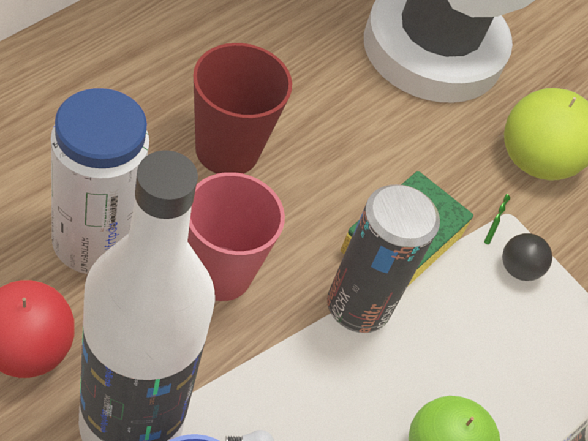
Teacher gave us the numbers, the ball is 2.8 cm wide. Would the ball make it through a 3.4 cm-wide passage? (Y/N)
Y
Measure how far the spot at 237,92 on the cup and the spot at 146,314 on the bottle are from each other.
about 26.7 cm
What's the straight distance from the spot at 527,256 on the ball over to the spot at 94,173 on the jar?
about 26.5 cm
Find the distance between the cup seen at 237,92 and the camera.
about 63.9 cm
